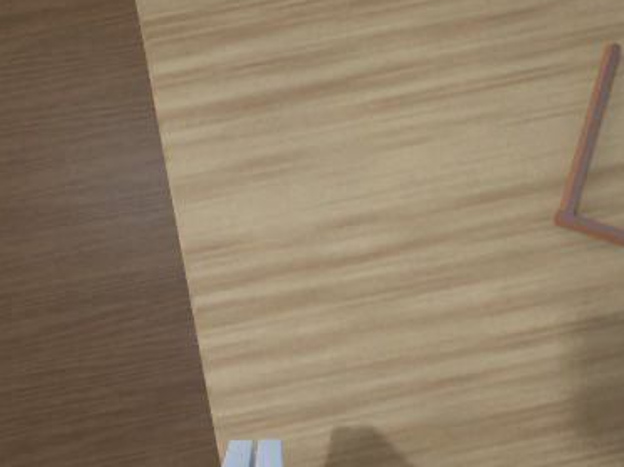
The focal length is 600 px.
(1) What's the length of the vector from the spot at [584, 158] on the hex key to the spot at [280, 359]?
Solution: 0.103 m
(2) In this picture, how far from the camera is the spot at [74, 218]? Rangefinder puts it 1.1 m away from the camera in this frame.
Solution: 1.1 m
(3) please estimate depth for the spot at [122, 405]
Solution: 1.039 m
